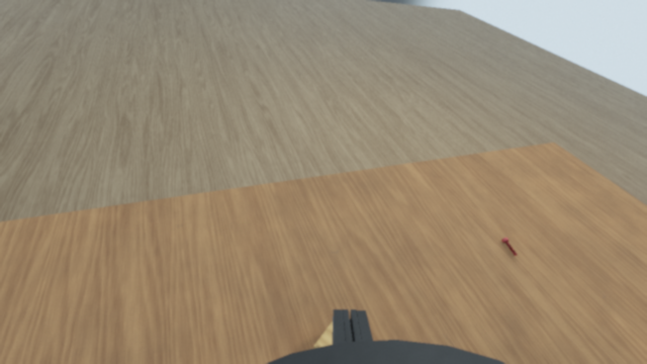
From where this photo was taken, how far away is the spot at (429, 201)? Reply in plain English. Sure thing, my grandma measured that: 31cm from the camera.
It's 31cm.
